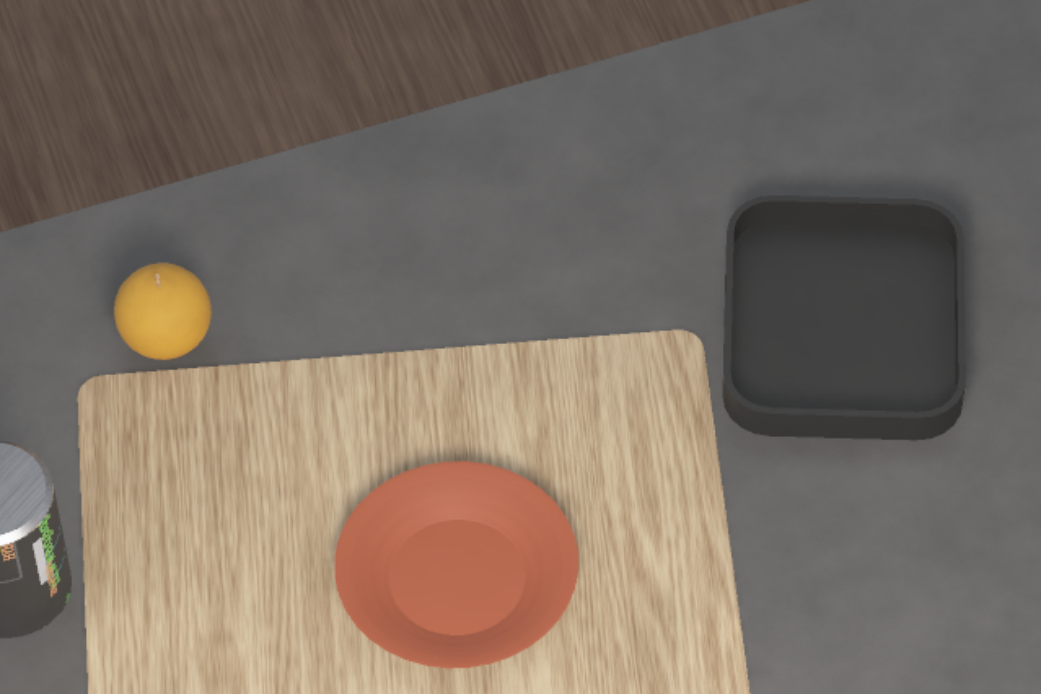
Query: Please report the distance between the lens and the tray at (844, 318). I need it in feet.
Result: 8.7 ft
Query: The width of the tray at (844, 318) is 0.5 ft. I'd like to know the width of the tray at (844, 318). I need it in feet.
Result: 0.5 ft
